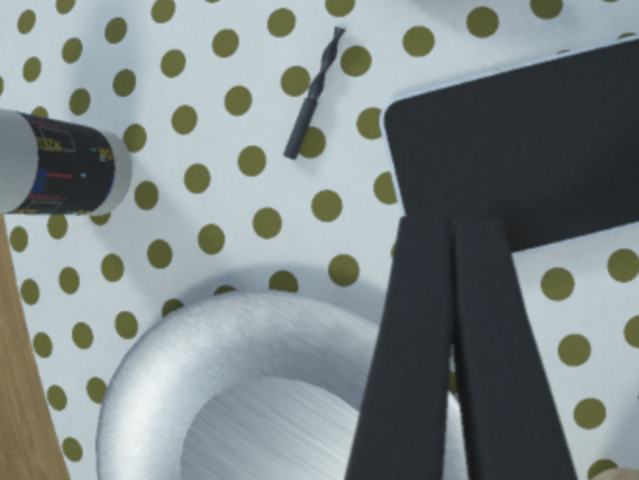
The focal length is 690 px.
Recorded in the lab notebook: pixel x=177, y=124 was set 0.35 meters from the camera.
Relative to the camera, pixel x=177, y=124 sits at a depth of 0.35 meters.
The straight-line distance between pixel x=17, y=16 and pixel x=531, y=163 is 0.313 meters.
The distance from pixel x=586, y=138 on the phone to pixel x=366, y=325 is 0.128 meters.
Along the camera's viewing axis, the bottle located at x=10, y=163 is 0.268 meters out.
